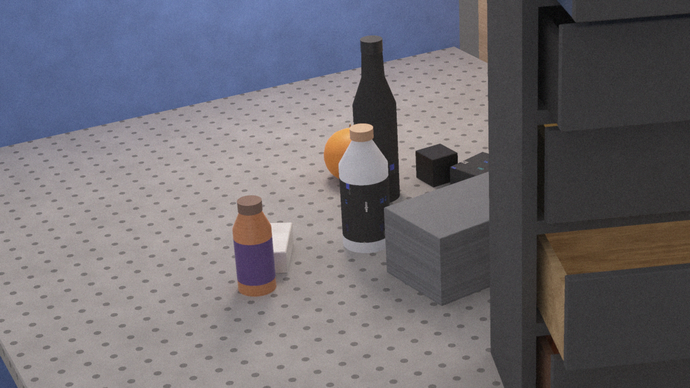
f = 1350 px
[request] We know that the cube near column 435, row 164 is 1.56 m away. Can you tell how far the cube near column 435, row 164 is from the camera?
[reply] 1.56 m
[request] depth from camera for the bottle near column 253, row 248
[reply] 1.33 m
